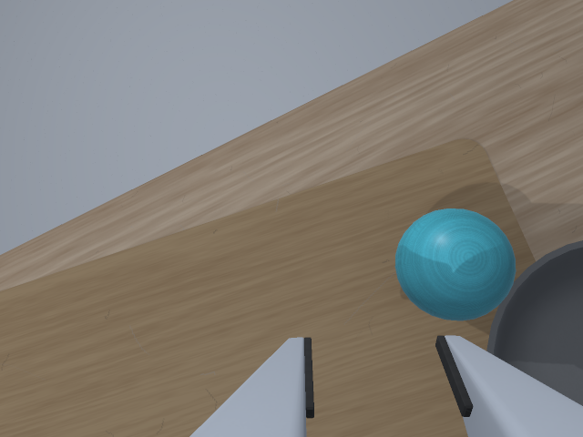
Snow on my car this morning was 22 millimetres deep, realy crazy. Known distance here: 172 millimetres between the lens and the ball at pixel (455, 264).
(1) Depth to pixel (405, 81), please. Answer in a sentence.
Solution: That's 250 millimetres.
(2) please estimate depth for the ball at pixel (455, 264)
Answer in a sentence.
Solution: You said it's 172 millimetres.
